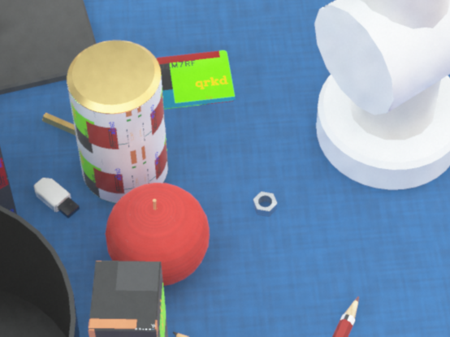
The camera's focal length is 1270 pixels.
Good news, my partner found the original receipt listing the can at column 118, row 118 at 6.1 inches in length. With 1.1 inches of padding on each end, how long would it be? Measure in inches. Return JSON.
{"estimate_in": 8.3}
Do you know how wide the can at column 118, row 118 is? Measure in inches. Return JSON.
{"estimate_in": 3.3}
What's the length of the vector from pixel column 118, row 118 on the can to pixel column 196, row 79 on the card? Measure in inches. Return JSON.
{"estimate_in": 9}
